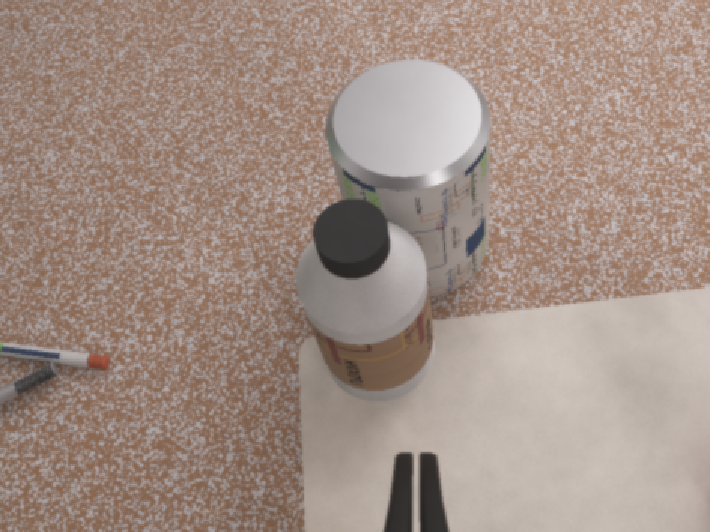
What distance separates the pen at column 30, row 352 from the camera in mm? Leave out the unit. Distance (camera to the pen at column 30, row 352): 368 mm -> 368
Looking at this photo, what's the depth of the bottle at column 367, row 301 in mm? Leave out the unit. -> 281
